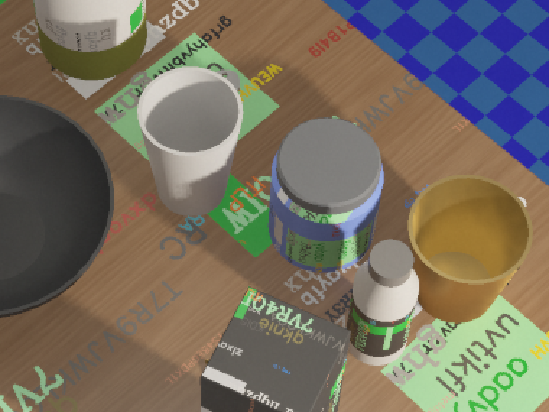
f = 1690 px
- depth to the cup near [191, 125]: 128.8 centimeters.
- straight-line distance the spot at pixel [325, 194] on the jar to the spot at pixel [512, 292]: 18 centimeters.
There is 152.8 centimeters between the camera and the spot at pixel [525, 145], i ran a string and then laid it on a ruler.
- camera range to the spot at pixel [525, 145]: 152.8 centimeters.
